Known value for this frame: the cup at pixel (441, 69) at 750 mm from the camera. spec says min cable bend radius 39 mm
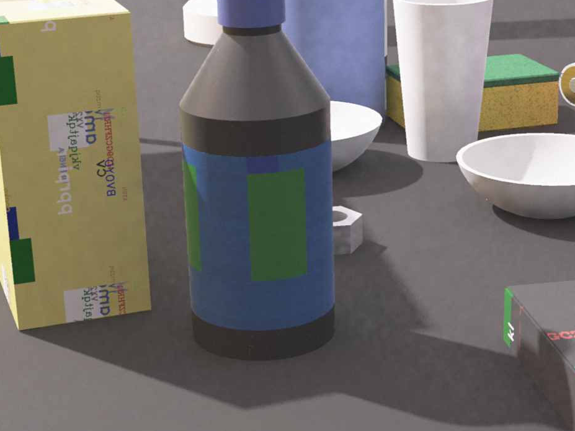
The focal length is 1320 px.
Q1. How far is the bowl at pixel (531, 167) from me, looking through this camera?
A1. Around 723 mm.

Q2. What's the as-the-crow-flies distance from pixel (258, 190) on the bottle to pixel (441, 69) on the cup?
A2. Around 277 mm.

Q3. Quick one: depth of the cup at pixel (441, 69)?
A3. 750 mm.

